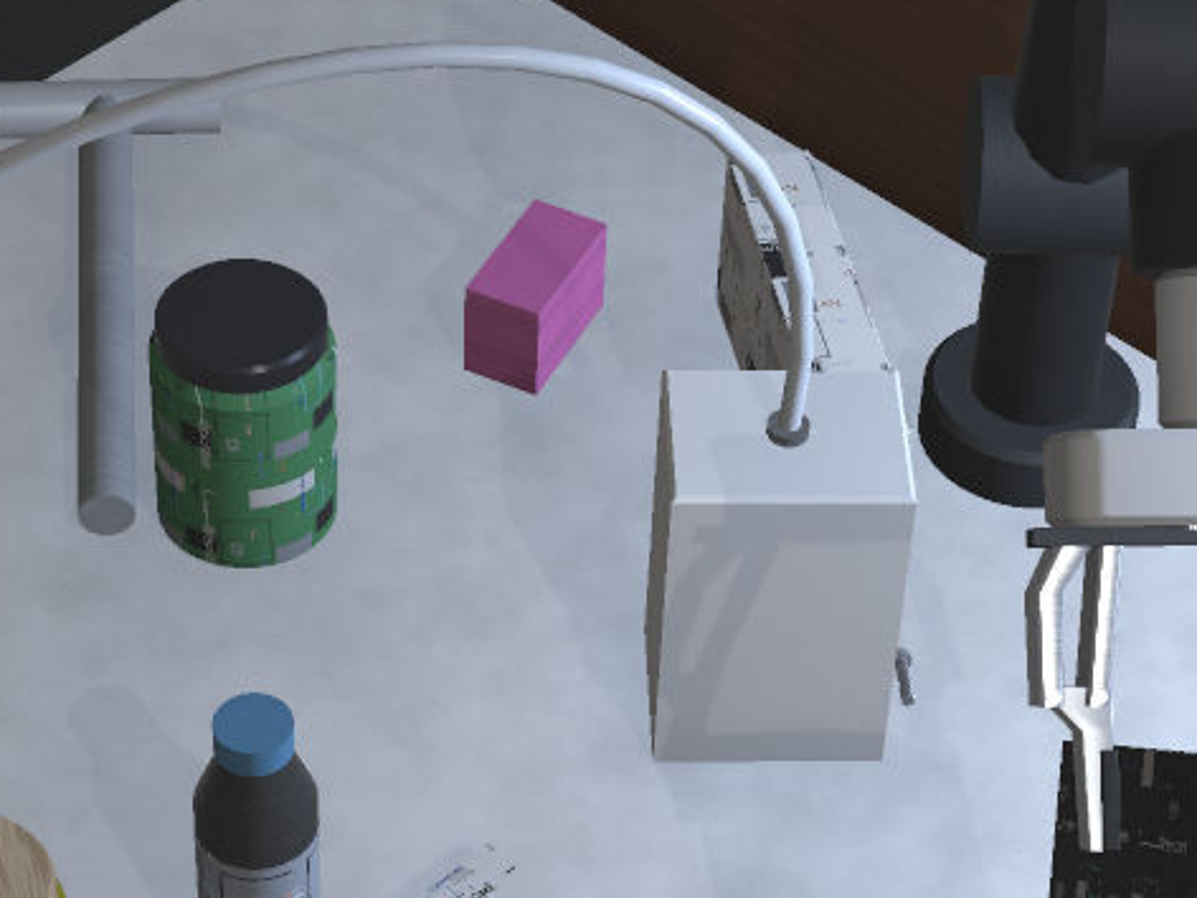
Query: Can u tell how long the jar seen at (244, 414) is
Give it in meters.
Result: Estimated 0.13 metres.
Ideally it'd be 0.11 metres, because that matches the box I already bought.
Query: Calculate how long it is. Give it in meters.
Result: close to 0.13 metres
